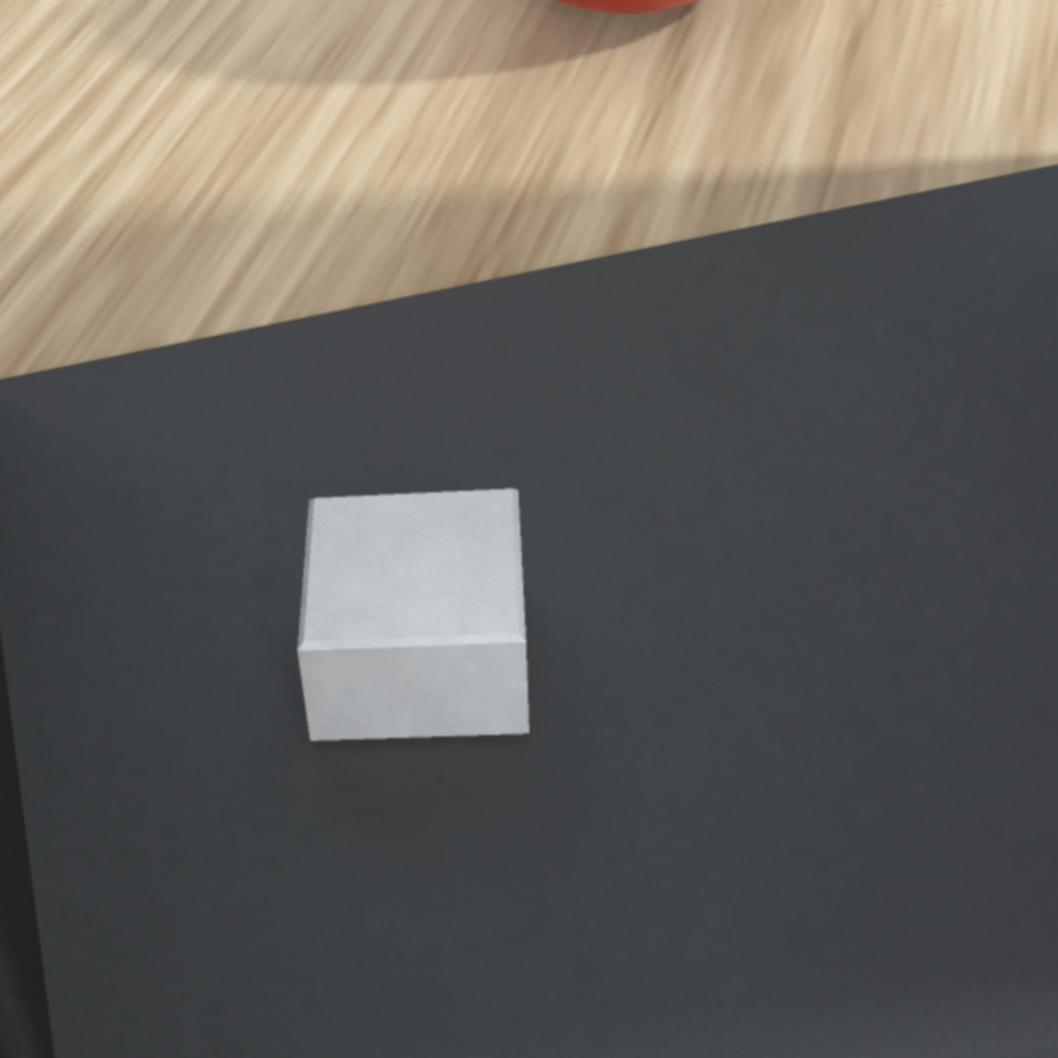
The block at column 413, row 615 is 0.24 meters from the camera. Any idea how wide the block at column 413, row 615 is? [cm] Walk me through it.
Distance from the camera = 24.0 cm (as stated)
Edge pixels: (301, 619), (523, 611)
Size in the image = sqrt((523 - 301)**2 + (619 - 611)**2) = 222 px
Focal length ~ 1920 px
Physical size = distance from the camera * size in the image / focal length = 24.0 * 222 / 1920 = 2.8 cm
